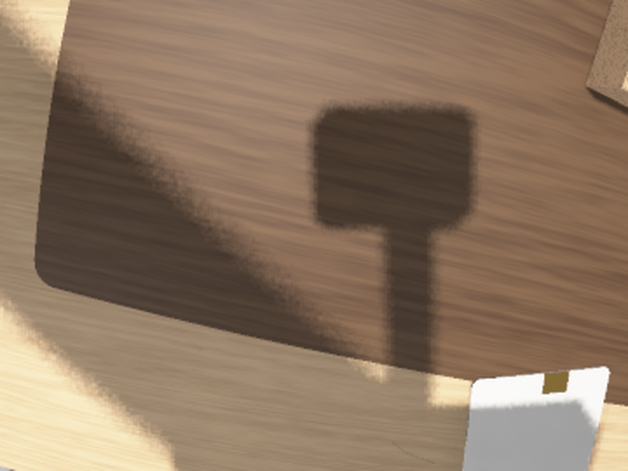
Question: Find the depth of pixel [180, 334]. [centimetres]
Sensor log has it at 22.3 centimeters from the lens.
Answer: 22.3 centimeters.

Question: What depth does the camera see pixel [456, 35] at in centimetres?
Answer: 18.8 centimeters.

